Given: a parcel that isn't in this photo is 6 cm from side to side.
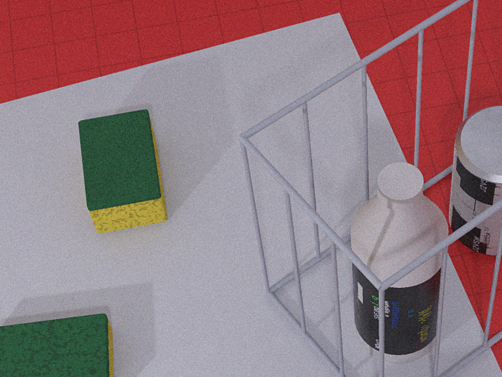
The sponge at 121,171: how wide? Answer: 6.3 cm.
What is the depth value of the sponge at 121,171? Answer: 96.5 cm.
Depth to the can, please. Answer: 87.2 cm.
